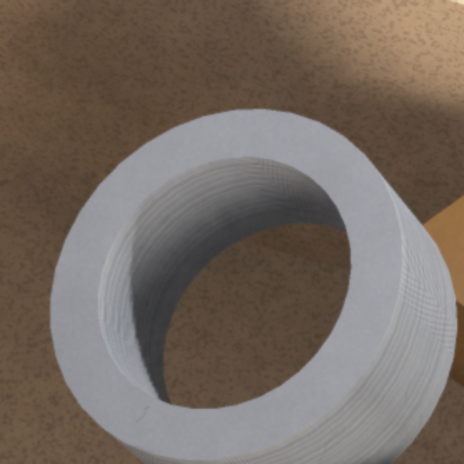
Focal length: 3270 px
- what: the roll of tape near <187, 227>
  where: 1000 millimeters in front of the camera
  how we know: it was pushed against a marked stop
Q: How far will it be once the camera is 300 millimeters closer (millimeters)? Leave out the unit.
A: 700
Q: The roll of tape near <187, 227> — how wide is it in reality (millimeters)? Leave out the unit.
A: 121
